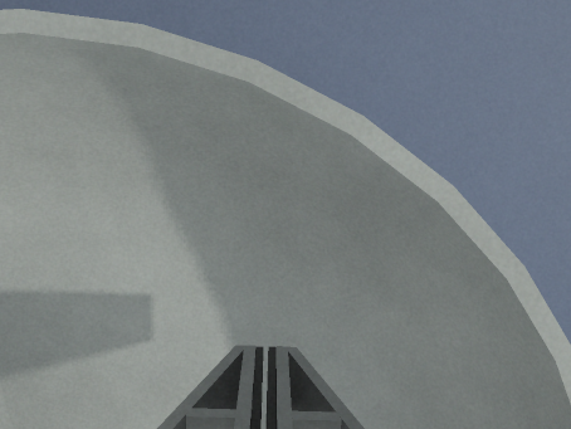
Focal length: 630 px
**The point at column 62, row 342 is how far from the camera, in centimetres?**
15.7 cm

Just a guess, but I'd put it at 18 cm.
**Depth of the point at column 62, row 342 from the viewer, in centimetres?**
15.7 cm

